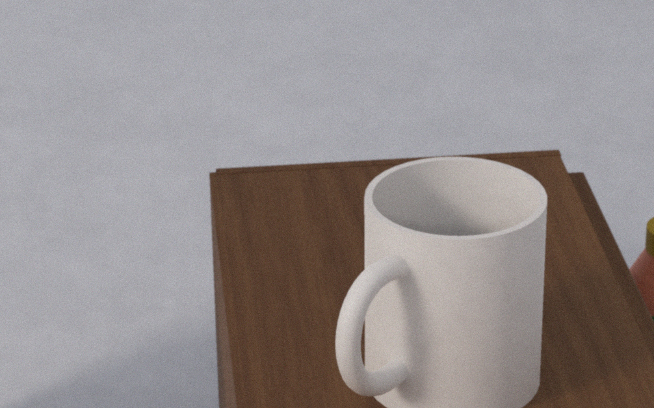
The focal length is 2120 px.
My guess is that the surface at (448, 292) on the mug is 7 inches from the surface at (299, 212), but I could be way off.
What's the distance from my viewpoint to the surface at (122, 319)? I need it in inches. Around 49 inches.
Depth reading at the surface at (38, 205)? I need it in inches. Around 54 inches.
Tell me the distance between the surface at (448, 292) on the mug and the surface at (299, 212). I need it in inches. Around 8 inches.
